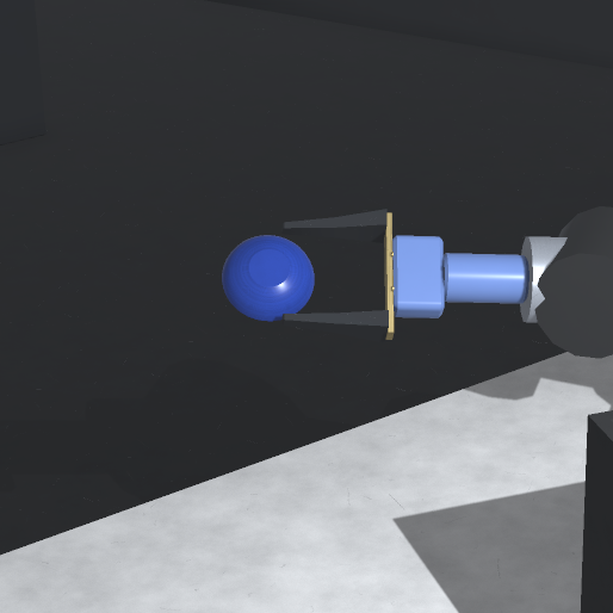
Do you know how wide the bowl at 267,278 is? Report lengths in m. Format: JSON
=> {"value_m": 0.08}
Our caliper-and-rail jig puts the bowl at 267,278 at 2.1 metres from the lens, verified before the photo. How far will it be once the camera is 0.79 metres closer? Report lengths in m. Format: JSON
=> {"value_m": 1.31}
